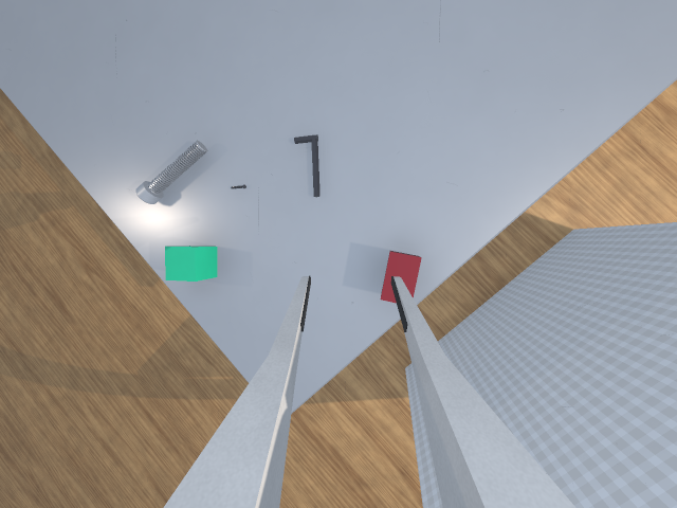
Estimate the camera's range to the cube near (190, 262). 292 millimetres
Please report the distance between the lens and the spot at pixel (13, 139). 1160 millimetres
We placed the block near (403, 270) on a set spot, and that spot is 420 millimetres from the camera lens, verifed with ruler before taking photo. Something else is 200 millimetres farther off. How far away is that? 620 millimetres
